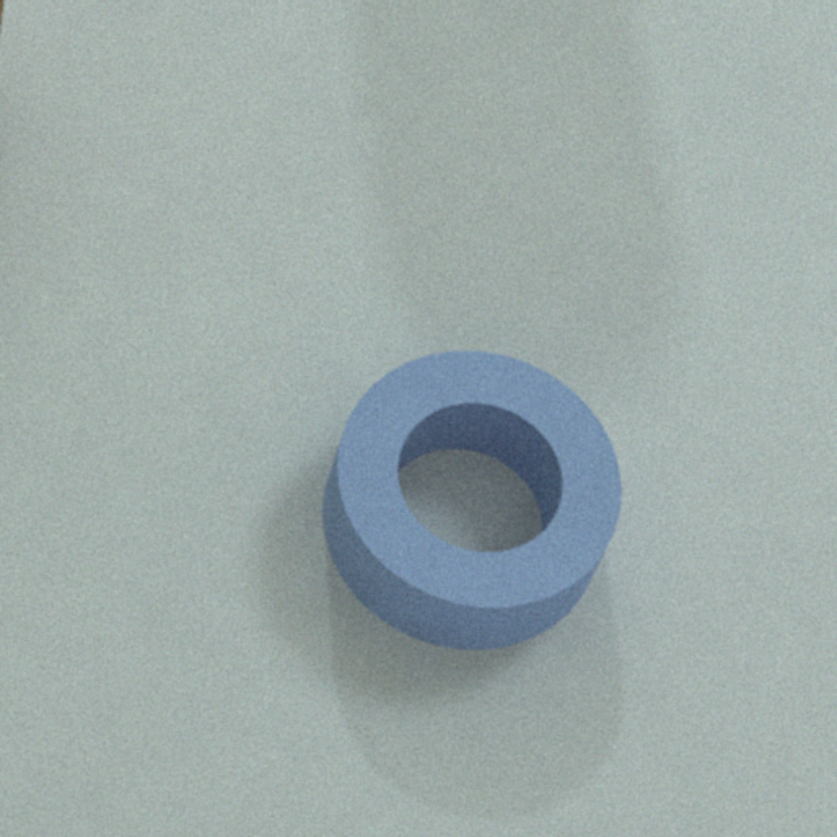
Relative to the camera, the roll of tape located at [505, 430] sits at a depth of 0.729 m.
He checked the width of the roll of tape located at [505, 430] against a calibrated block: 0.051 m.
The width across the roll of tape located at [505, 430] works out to 0.051 m.
